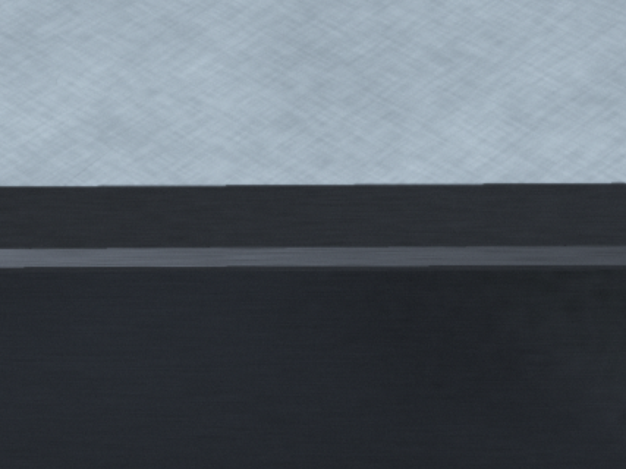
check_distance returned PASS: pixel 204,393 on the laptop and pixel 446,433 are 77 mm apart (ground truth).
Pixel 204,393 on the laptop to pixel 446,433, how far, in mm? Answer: It comes to 77 mm.
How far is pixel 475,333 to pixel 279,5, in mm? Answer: It comes to 471 mm.
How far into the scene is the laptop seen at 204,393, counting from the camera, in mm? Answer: That's 950 mm.
